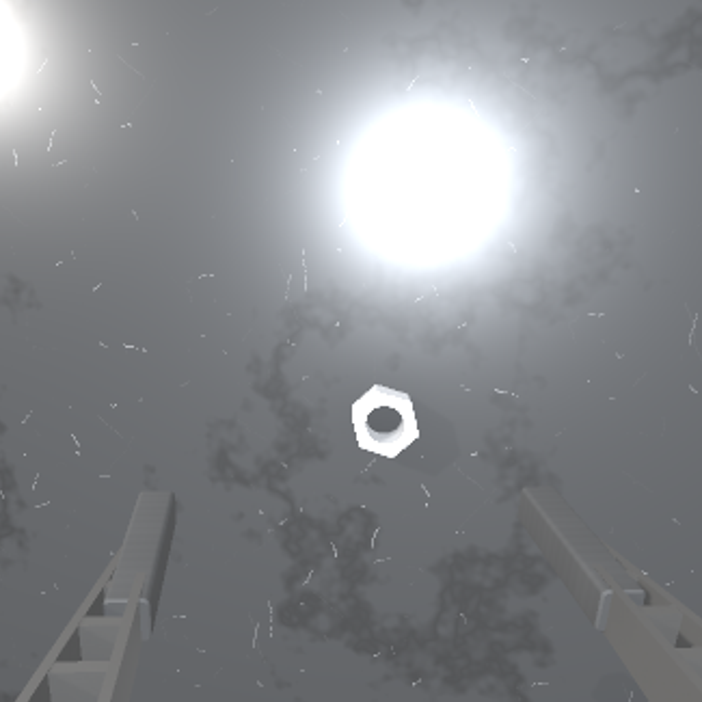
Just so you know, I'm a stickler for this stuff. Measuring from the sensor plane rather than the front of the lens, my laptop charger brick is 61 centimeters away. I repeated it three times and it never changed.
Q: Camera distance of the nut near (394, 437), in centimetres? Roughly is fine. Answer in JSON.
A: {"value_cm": 25}
